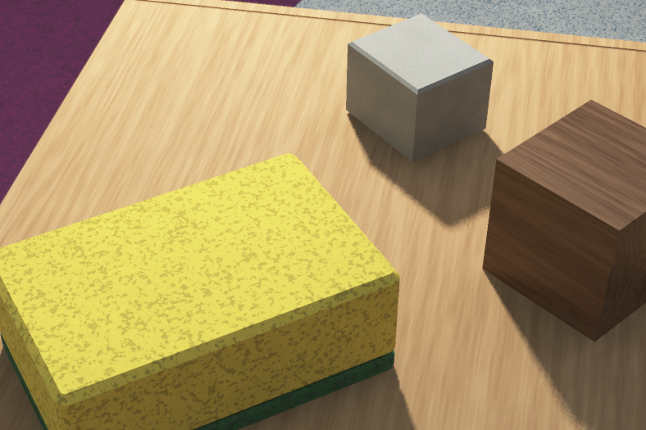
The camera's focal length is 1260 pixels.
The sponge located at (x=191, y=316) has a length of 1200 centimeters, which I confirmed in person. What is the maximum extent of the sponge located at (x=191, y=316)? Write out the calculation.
1200 centimeters can't be right, so I'll go by the picture.
Distance ≈ 33.8 cm
Endpoints: (18, 378), (368, 240)
Size in the image = sqrt((368 - 18)^2 + (378 - 240)^2) = 376 px
Actual size = distance * size in the image / focal length = 33.8 * 376 / 1260 = 10.1 cm
